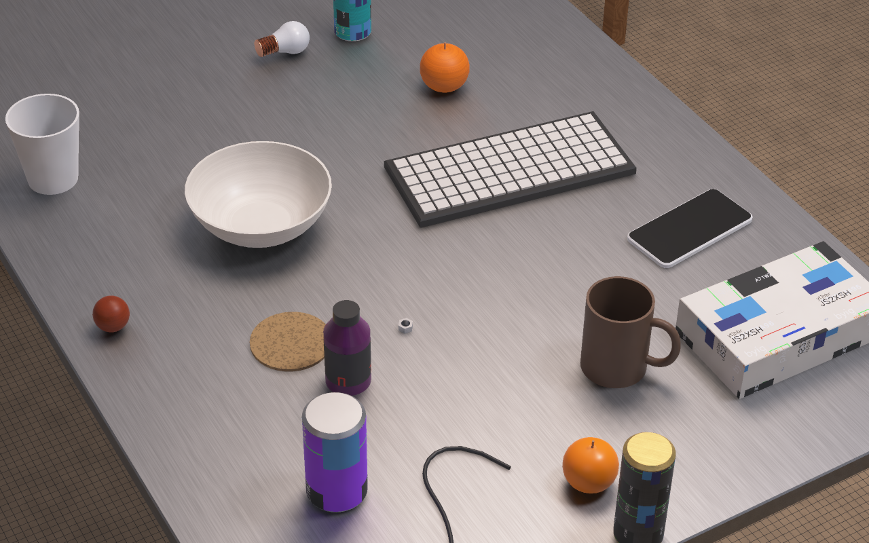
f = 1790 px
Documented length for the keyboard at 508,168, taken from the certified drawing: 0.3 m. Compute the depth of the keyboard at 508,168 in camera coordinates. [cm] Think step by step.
True size = 30.0 cm (given)
Edge pixels: (400, 194), (616, 140)
Size in pixels = sqrt((616 - 400)^2 + (194 - 140)^2) = 223 px
Depth = focal length * true size / size in pixels = 1790 * 30.0 / 223 = 240.8 cm
